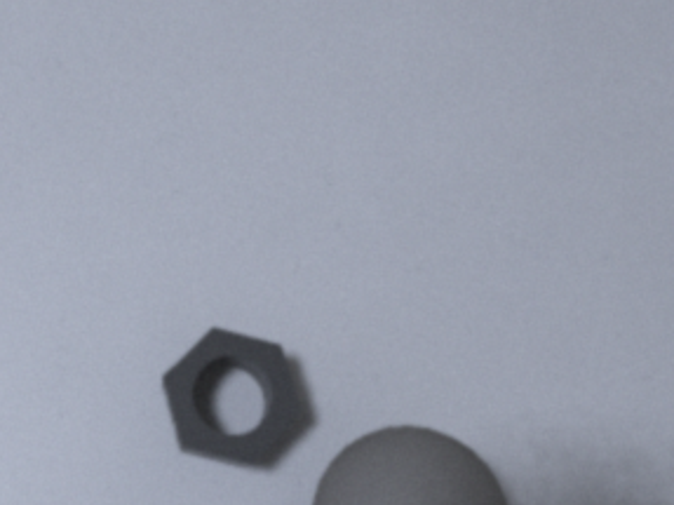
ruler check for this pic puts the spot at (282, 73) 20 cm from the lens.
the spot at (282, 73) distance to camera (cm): 20
